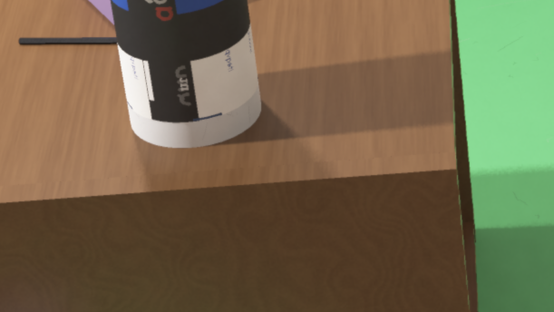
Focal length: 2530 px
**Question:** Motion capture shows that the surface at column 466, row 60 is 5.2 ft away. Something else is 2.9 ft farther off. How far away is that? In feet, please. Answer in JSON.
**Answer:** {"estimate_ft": 8.1}

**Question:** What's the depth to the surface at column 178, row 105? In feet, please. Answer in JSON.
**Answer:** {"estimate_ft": 3.6}

